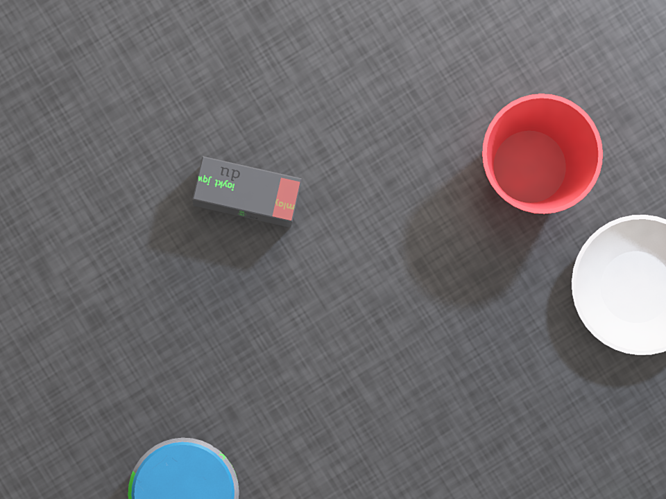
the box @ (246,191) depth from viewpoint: 1.9 m
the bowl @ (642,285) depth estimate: 2 m
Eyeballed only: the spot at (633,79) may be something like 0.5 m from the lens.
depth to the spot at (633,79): 2 m
